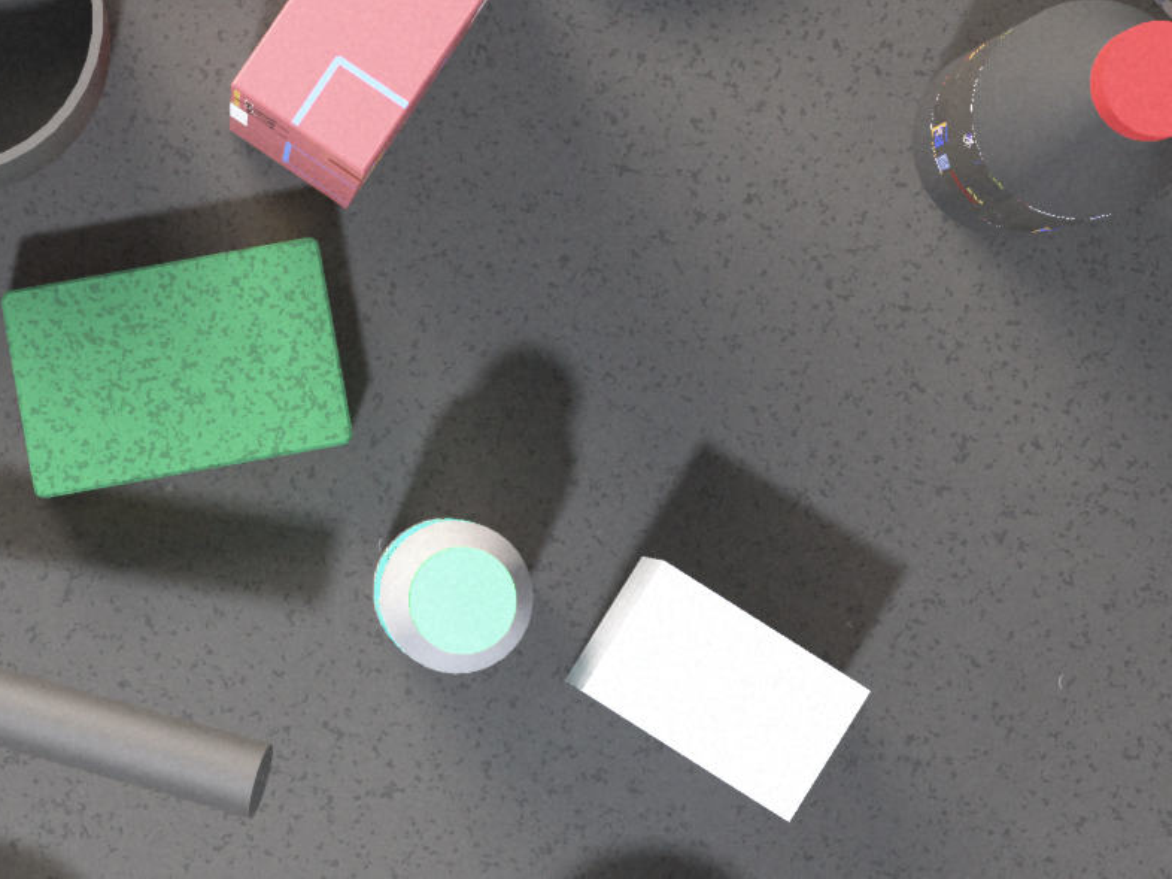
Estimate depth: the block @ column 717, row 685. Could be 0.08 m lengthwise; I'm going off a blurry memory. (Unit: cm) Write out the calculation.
Actual size ~ 7.9 cm
Opposite edges: (605, 614), (828, 755)
Size in the image = sqrt((828 - 605)**2 + (755 - 614)**2) = 264 px
Focal length ~ 4690 px
Distance from the camera = focal length * actual size / size in the image = 4690 * 7.9 / 264 = 140.3 cm
